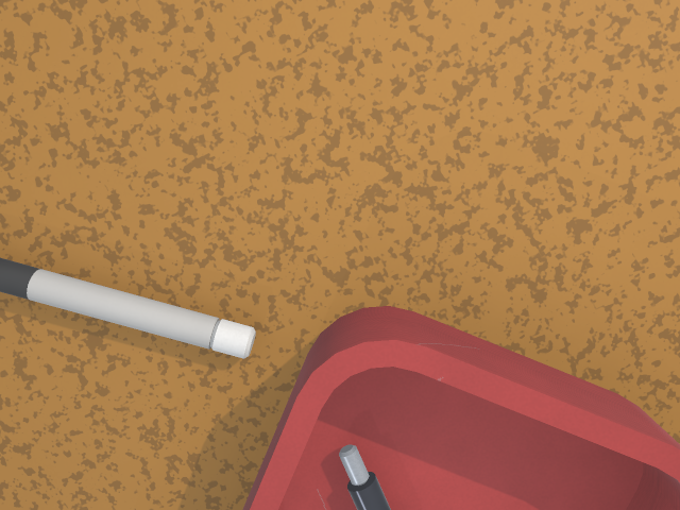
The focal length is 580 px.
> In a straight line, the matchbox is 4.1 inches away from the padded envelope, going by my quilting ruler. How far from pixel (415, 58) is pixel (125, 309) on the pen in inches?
4.1 inches
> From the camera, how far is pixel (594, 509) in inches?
6.8 inches
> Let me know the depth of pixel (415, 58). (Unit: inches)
6 inches
